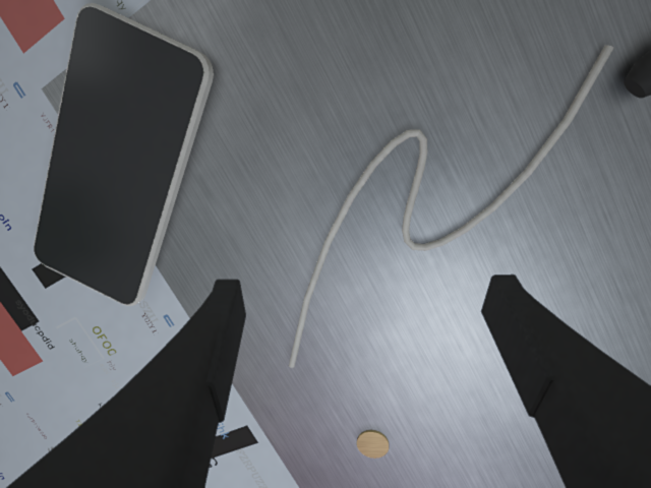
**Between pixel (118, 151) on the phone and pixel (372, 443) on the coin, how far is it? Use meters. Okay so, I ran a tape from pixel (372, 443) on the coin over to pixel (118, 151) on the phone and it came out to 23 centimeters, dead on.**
0.23 m.

